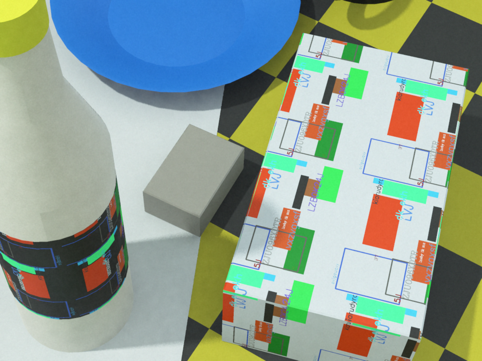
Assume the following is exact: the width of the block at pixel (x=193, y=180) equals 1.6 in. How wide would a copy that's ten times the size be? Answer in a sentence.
That would be 16 in.

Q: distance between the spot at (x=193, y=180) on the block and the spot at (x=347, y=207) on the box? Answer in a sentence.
I get 3.8 in.

